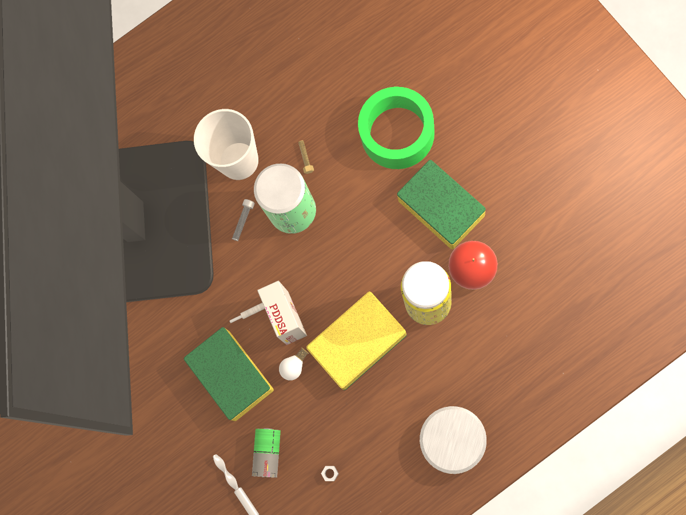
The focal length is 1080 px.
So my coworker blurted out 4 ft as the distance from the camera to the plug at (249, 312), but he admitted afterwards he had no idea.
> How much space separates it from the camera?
4.8 ft
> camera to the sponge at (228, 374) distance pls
4.7 ft
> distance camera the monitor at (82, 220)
3.9 ft
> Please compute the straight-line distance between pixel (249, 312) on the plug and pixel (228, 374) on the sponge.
0.3 ft
